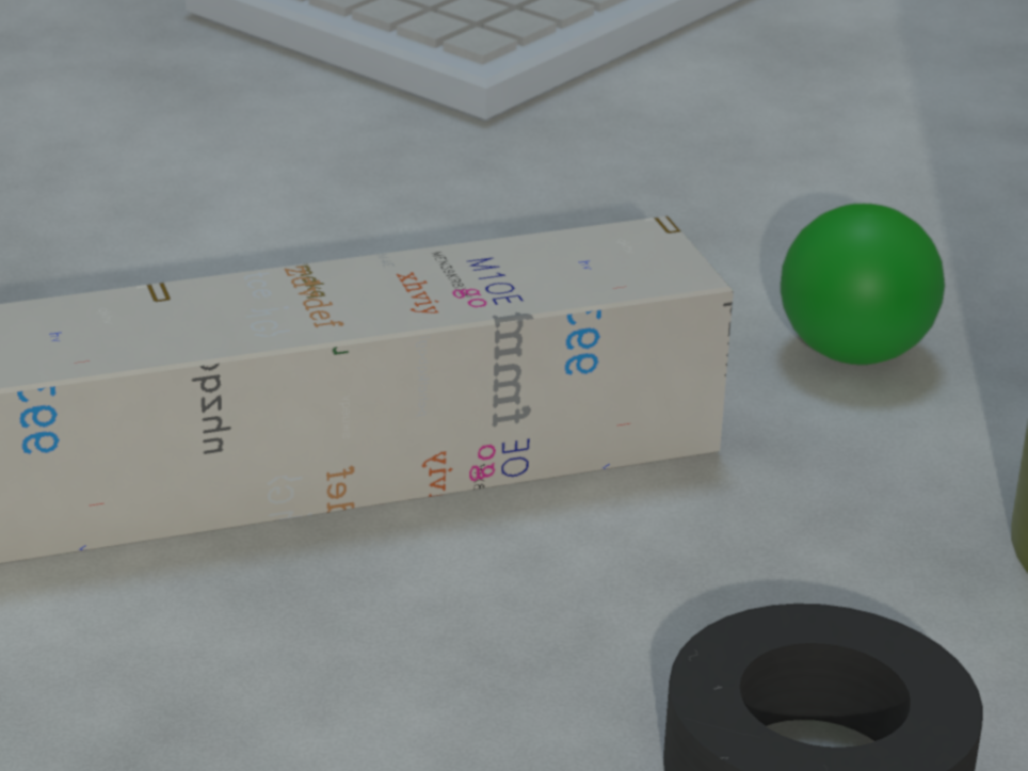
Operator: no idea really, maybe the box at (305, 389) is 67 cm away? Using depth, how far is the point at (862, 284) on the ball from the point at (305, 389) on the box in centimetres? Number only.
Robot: 14
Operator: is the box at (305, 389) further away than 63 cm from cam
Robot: no
